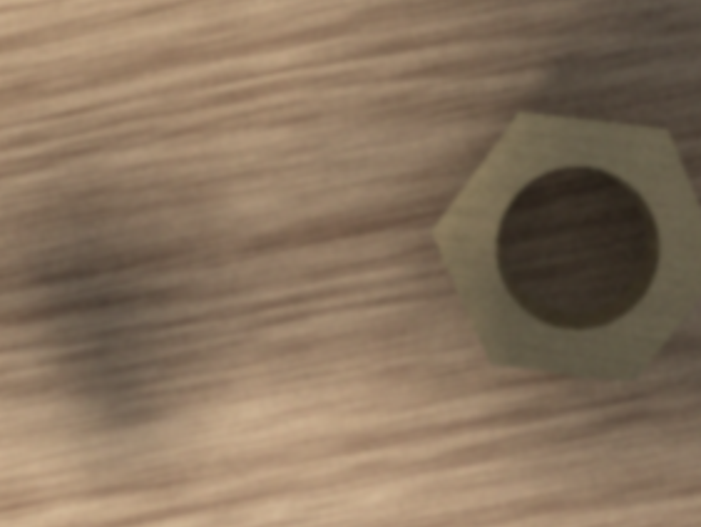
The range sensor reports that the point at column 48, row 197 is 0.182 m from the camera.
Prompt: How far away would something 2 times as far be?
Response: 0.364 m

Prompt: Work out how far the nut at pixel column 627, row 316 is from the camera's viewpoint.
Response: about 0.147 m

